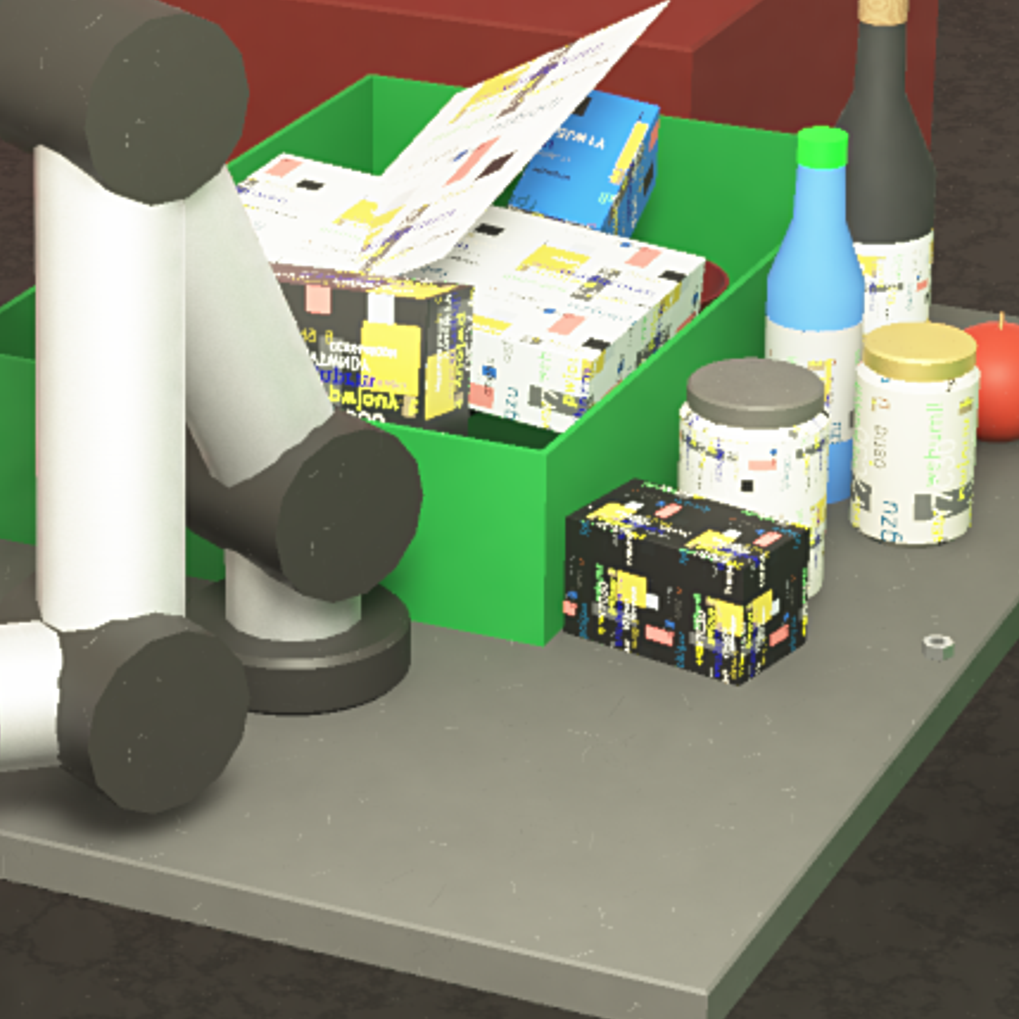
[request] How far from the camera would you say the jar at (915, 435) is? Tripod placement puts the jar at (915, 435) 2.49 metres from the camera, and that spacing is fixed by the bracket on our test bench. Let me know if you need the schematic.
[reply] 2.49 metres
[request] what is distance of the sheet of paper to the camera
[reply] 2.68 metres
